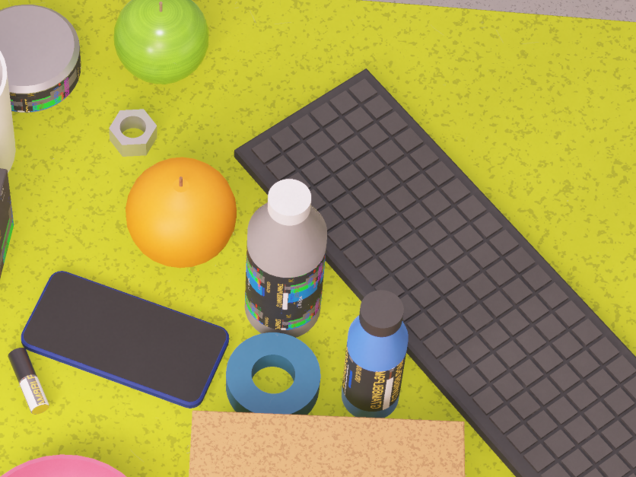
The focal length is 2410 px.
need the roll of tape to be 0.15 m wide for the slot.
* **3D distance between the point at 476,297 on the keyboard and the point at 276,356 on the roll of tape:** 0.16 m
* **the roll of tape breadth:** 0.07 m
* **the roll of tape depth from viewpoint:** 1.76 m
